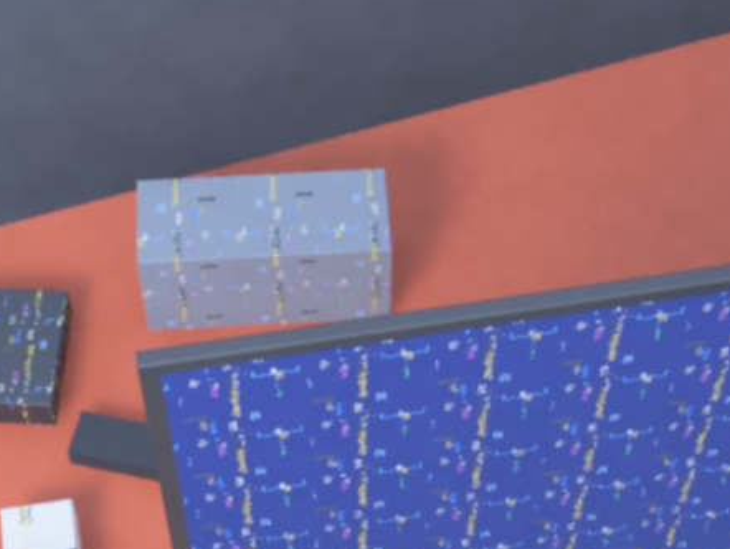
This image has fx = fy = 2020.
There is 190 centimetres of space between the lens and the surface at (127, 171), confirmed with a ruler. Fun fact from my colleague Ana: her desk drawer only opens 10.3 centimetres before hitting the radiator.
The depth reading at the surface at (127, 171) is 190 centimetres.
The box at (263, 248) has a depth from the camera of 127.6 centimetres.
